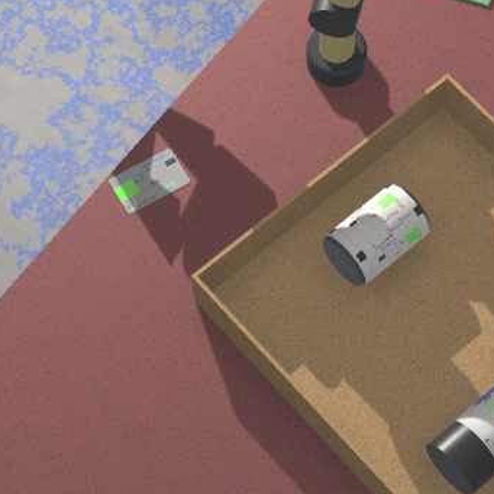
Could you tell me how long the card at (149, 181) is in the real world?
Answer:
about 0.3 feet
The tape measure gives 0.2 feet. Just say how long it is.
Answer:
0.2 feet
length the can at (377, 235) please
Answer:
about 0.3 feet
